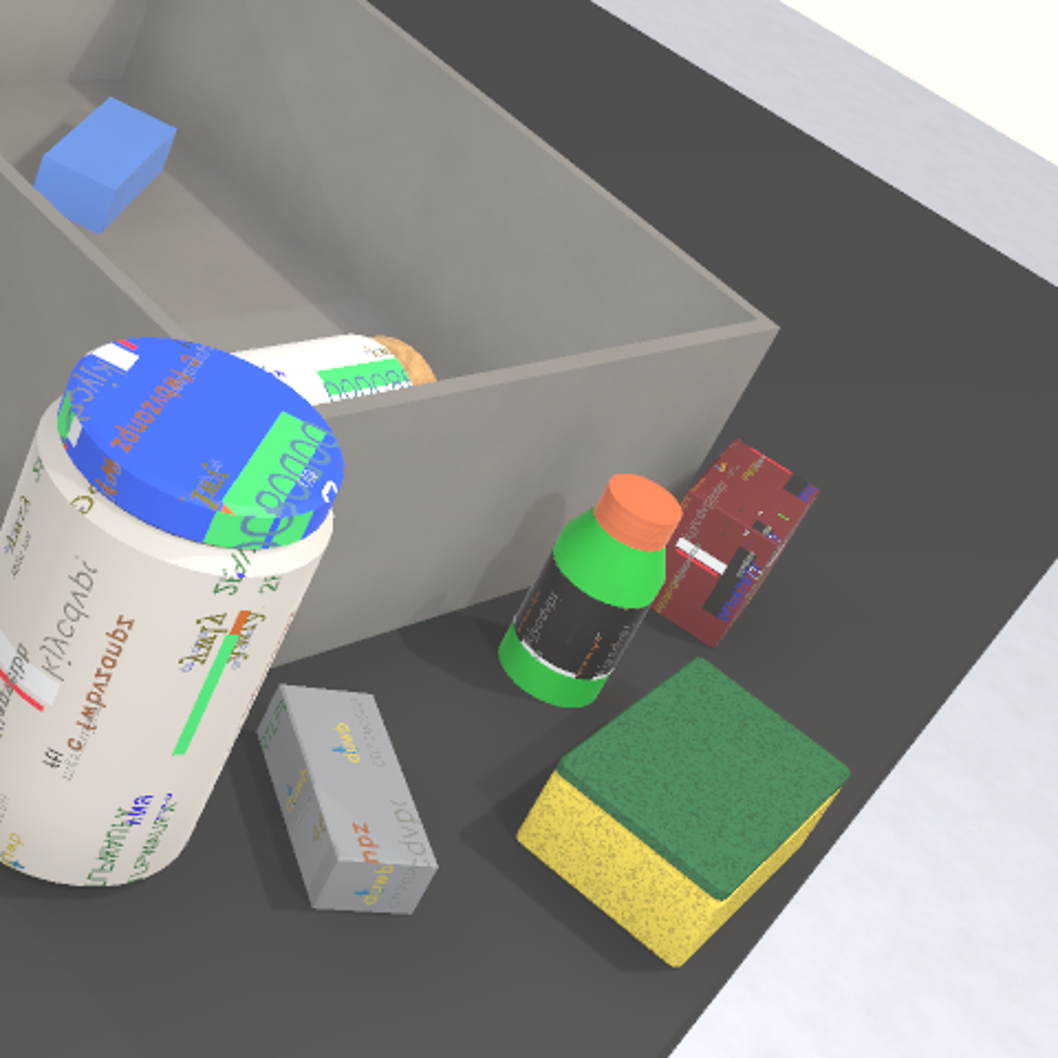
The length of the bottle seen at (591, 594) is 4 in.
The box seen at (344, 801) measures 2 in across.
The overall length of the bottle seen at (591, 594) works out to 4 in.
